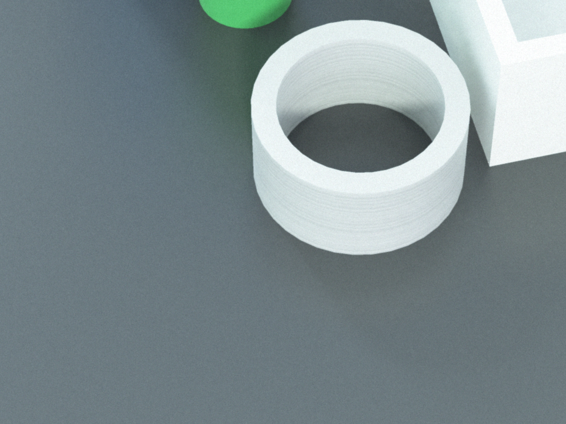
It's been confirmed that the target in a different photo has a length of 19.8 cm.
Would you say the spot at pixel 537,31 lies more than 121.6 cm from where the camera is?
No.

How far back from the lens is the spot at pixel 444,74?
It's about 96.8 cm away.

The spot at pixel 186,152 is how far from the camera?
About 100.4 cm.

